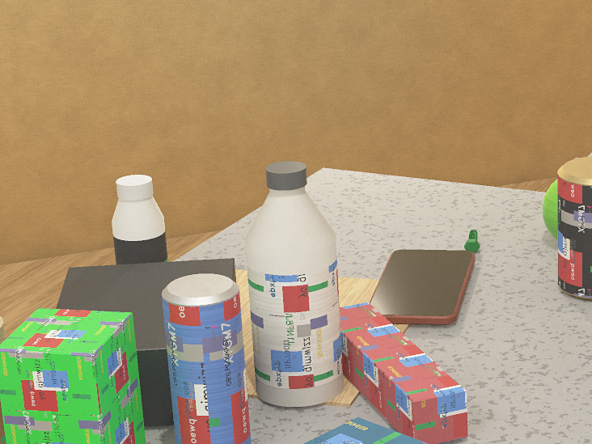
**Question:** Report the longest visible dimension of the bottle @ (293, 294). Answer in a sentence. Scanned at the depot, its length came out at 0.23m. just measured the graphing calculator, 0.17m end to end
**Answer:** The longest visible dimension of the bottle @ (293, 294) is 0.23m.

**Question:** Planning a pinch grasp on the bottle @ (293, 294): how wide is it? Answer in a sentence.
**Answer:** In reality, the bottle @ (293, 294) is 0.08m wide.

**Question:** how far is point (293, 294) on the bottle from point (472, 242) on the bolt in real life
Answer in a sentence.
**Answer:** In the real scene, point (472, 242) on the bolt and point (293, 294) on the bottle are separated by 0.45m, point to point.

